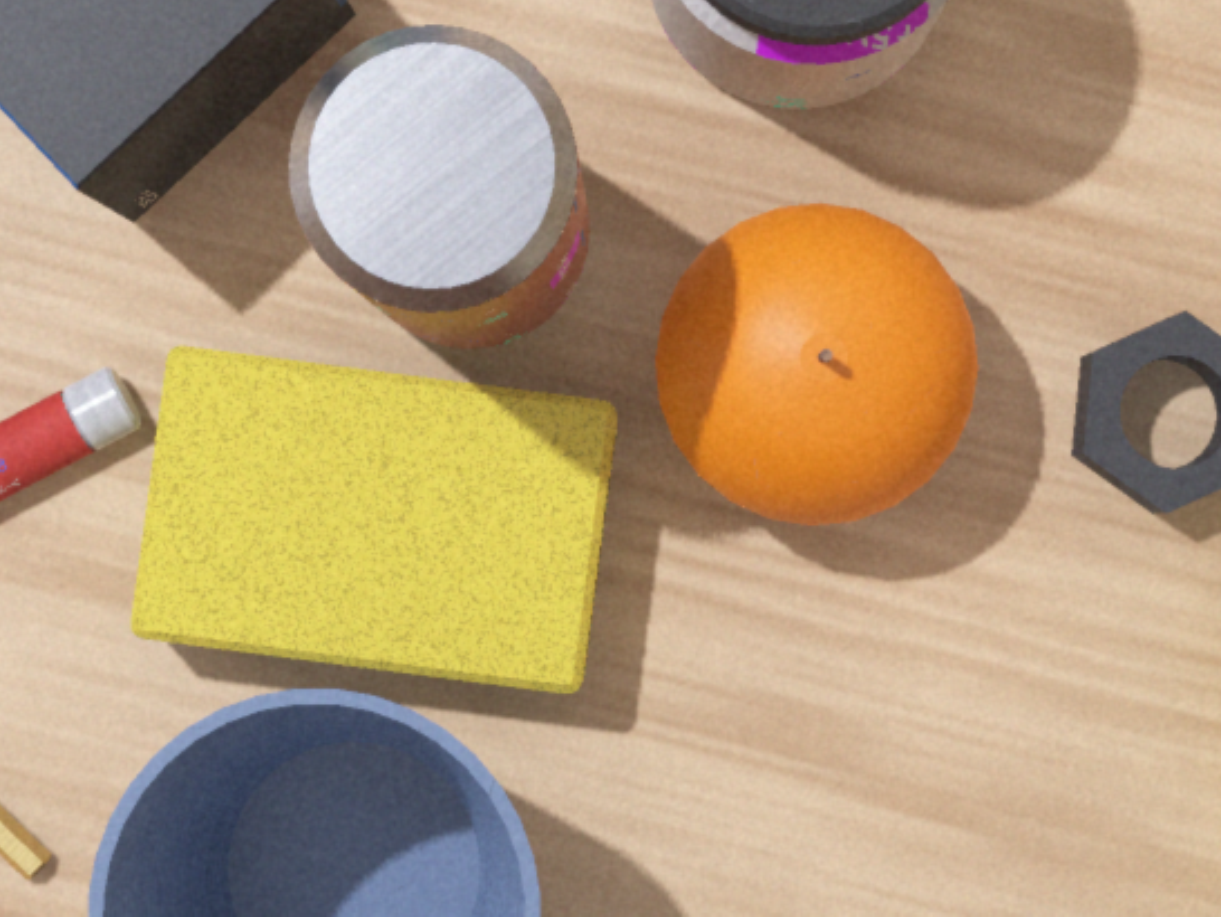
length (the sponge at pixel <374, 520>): 97 mm
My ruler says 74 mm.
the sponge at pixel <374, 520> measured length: 74 mm
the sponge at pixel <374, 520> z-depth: 524 mm
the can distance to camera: 447 mm
